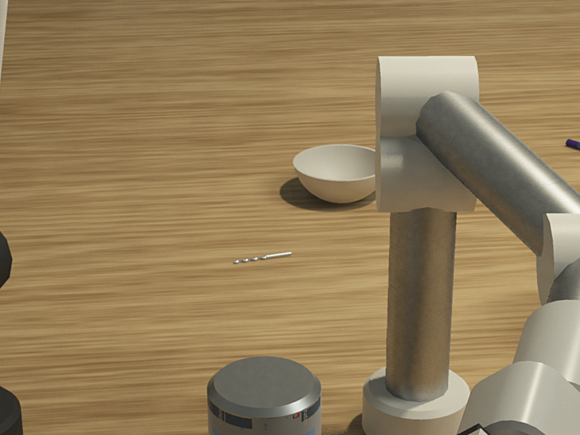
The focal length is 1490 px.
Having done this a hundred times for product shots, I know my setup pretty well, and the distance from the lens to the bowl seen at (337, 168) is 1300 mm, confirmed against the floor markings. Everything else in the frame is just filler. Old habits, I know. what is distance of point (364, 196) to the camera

1251 mm.

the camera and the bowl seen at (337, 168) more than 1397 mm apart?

No.

